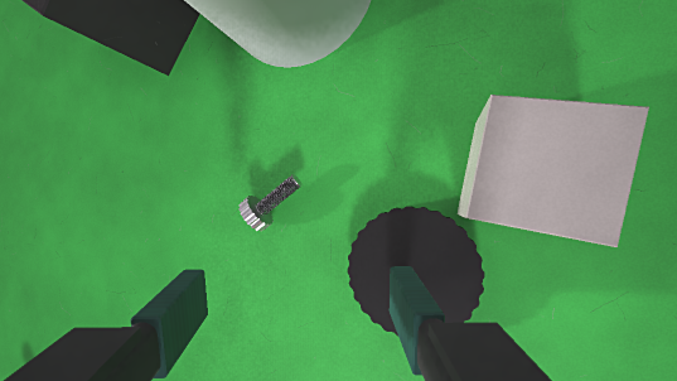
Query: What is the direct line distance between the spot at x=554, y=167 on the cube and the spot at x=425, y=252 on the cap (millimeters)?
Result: 59 mm
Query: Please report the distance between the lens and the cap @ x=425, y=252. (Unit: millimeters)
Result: 141 mm
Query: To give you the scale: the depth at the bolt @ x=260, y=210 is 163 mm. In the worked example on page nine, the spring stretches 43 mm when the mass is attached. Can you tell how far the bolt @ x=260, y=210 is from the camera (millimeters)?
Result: 163 mm
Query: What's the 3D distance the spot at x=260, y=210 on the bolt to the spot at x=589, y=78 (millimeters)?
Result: 155 mm
